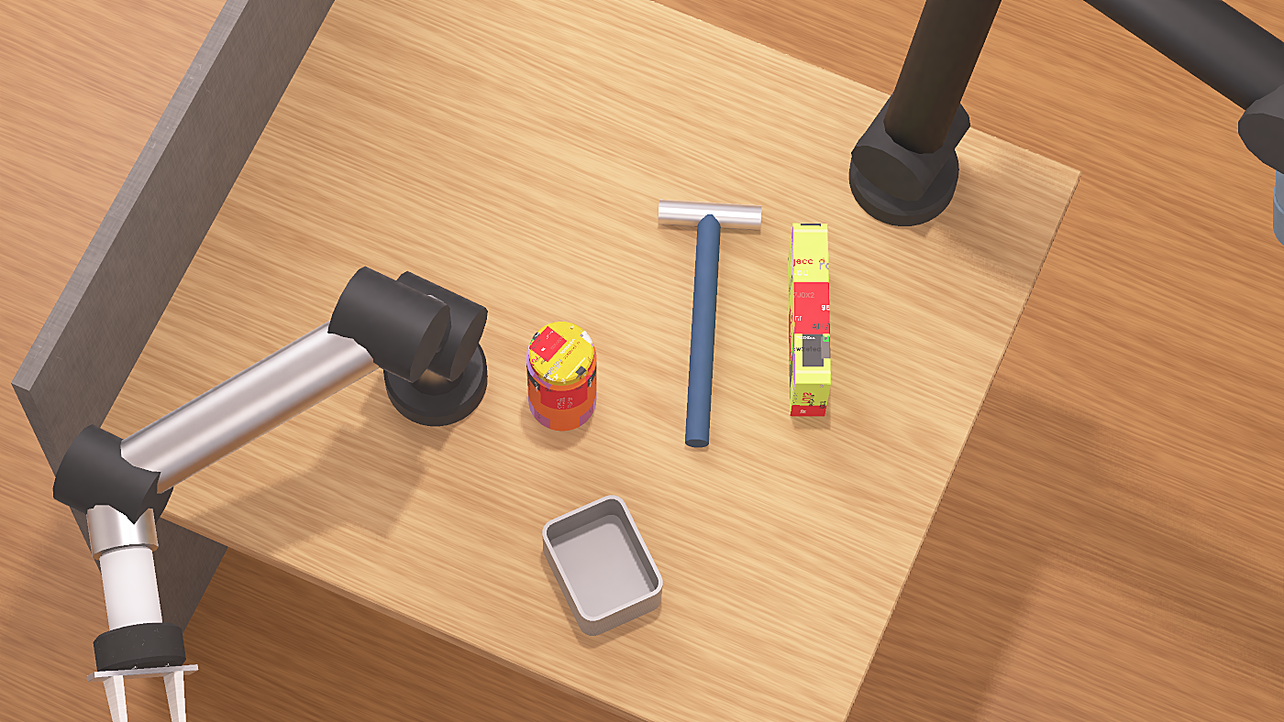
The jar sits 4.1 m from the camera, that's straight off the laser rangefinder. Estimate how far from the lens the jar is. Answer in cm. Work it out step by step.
Depth ≈ 410.0 cm (your figure)
So the depth is 410.0 cm.
